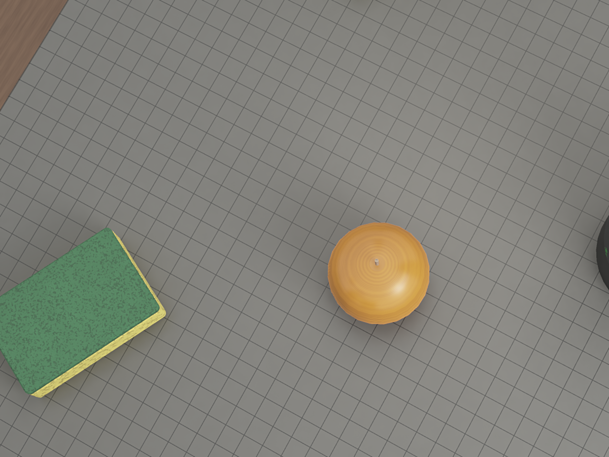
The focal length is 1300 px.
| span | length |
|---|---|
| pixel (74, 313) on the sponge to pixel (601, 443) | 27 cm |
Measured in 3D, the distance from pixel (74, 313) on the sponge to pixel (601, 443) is 27 cm.
